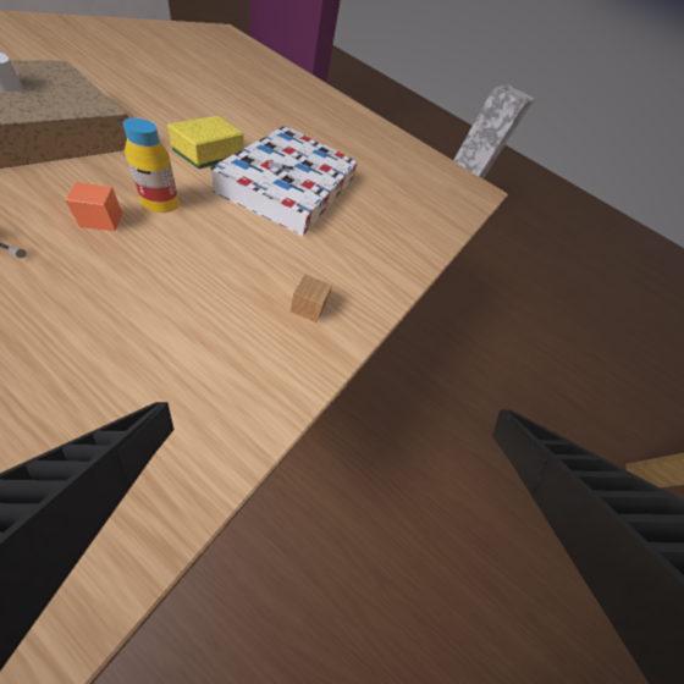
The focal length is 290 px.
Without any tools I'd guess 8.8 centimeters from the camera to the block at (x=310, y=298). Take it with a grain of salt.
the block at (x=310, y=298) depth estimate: 30.6 centimeters.
